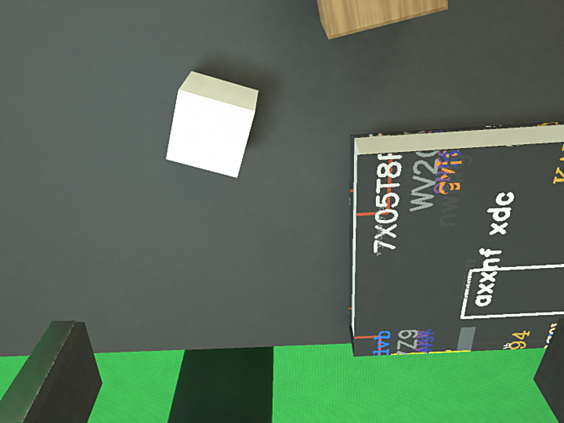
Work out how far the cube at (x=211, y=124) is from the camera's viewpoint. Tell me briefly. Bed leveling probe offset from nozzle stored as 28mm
The camera sees the cube at (x=211, y=124) at a depth of 195mm.
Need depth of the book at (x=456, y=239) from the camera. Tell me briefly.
The camera sees the book at (x=456, y=239) at a depth of 235mm.
